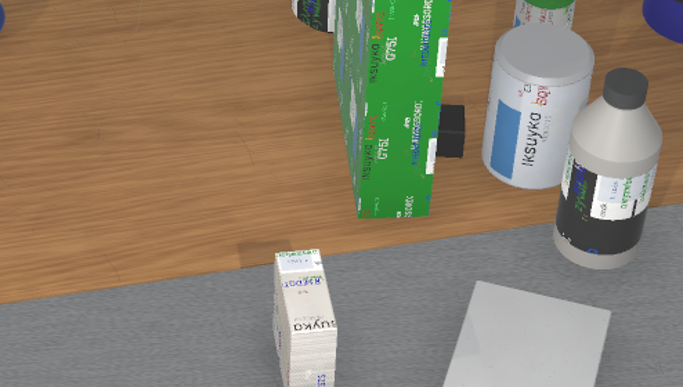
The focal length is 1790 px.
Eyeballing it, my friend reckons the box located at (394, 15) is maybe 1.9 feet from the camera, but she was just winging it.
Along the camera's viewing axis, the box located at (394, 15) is 4 feet out.
